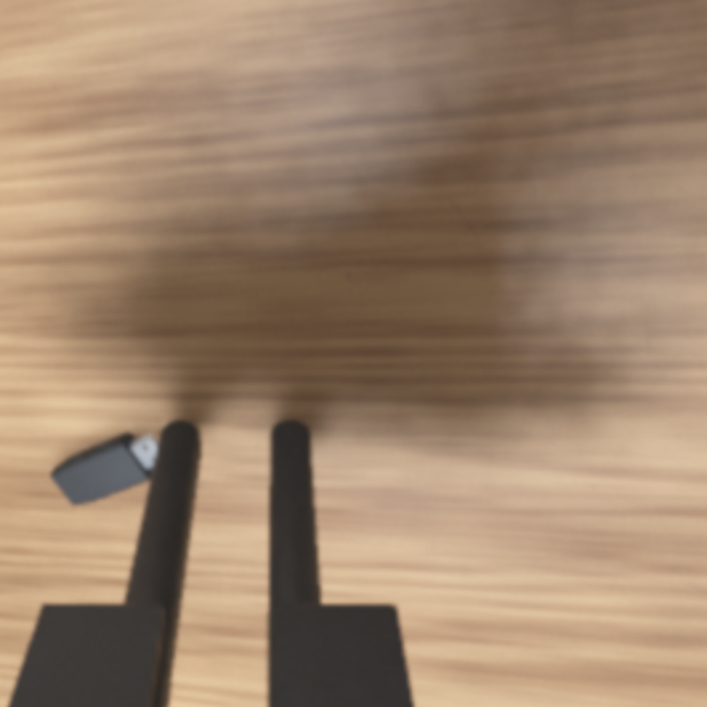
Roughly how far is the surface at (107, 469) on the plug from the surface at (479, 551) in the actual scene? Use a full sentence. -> Measured in 3D, the distance from the surface at (107, 469) on the plug to the surface at (479, 551) is 3.4 inches.
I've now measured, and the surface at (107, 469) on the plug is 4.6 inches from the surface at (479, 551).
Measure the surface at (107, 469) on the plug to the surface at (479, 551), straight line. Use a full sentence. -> The Euclidean distance from the surface at (107, 469) on the plug to the surface at (479, 551) measures 4.6 inches.
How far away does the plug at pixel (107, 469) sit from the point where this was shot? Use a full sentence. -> The depth of the plug at pixel (107, 469) is 9.2 inches.
